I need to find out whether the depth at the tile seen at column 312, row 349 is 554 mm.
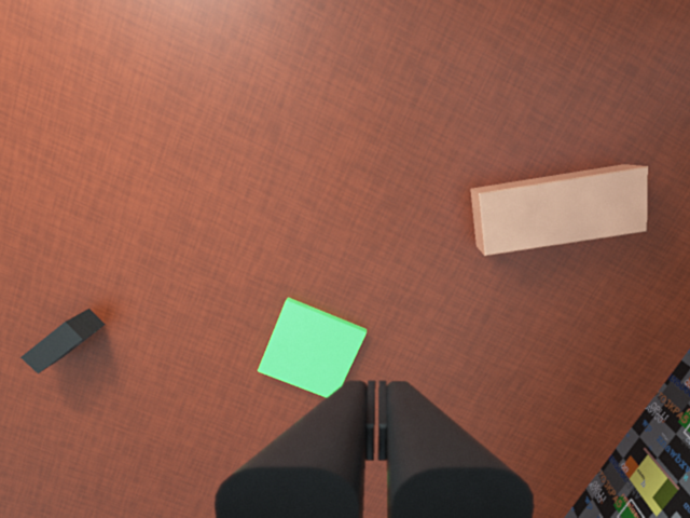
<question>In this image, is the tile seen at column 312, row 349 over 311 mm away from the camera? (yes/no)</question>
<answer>Yes.</answer>
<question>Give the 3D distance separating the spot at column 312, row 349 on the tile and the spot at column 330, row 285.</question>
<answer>68 mm.</answer>
